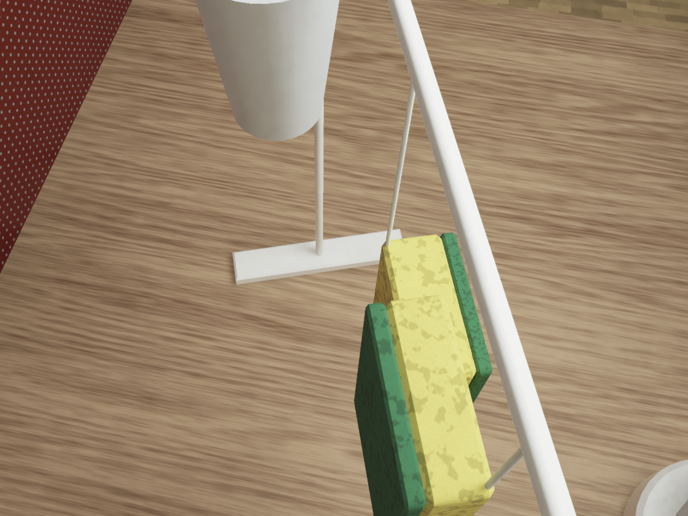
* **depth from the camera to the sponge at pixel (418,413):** 20 cm
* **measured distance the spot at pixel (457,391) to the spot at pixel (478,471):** 2 cm
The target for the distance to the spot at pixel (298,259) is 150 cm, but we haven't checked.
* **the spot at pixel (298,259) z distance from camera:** 66 cm
